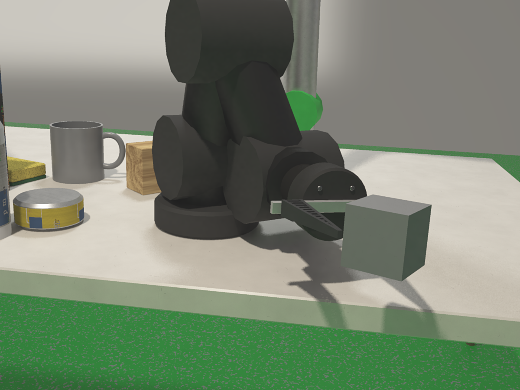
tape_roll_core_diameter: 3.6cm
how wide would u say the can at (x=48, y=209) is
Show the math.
Distance ≈ 72.9 cm
Endpoints: (13, 211), (83, 207)
Size in the image = √((83 − 13)² + (211 − 207)²) = 70 px
Focal length ≈ 580 px
Real size = distance × size in the image ÷ focal length = 72.9 × 70 ÷ 580 = 8.8 cm
